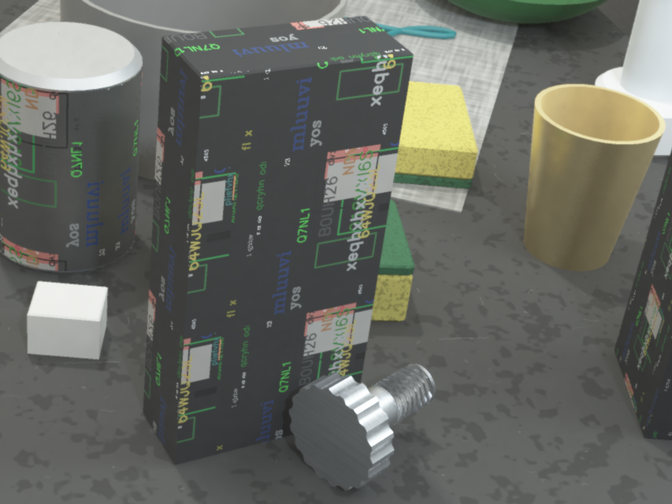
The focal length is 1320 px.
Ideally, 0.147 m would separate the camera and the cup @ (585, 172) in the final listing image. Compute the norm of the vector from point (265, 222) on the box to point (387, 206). Estimated: 0.056 m.
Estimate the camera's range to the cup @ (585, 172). Roughly 0.695 m from the viewpoint.
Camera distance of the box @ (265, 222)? I'd estimate 0.517 m.
